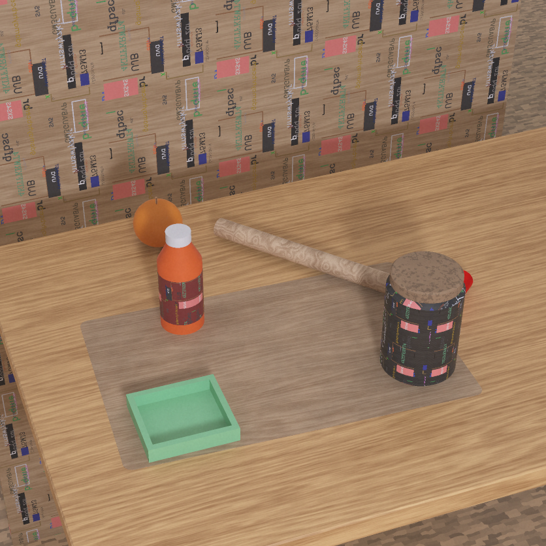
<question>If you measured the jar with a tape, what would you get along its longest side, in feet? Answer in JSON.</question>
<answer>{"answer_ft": 0.5}</answer>
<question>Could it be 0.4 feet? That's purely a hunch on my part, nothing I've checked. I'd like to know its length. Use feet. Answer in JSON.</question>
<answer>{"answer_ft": 0.5}</answer>
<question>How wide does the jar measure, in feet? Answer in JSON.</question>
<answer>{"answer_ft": 0.3}</answer>
